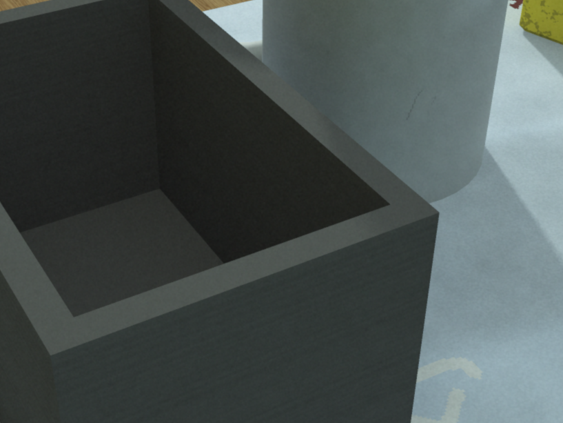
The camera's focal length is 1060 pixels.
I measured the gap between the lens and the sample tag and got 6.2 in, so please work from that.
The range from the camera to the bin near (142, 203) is 11.3 in.
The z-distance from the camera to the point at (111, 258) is 10.6 in.
